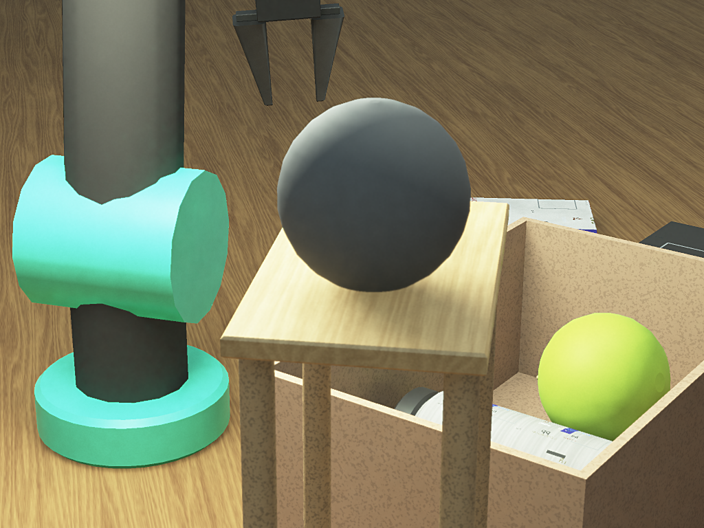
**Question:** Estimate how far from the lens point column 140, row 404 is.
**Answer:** approximately 928 millimeters

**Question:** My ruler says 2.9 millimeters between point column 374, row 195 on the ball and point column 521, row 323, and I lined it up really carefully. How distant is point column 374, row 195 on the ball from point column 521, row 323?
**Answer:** That 2.9 millimeters doesn't fit this picture. I'd estimate 583 millimeters.

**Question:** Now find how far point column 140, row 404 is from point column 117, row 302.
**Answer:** approximately 73 millimeters

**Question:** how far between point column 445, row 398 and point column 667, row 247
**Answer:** approximately 659 millimeters

